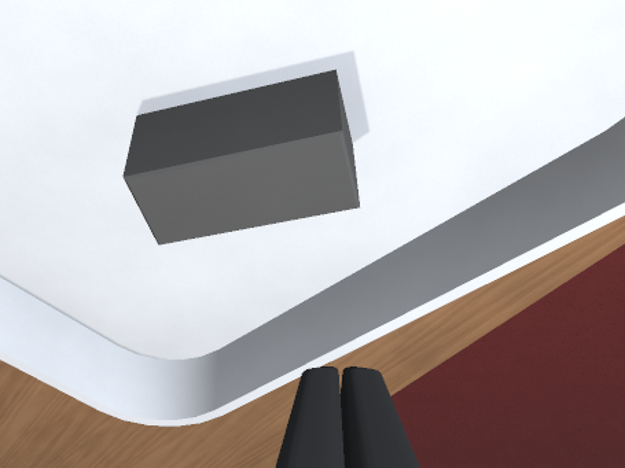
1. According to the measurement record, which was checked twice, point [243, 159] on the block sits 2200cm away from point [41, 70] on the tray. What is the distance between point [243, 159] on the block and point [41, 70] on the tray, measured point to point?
About 7.6cm, going by the photo. Is 2200cm a typo?
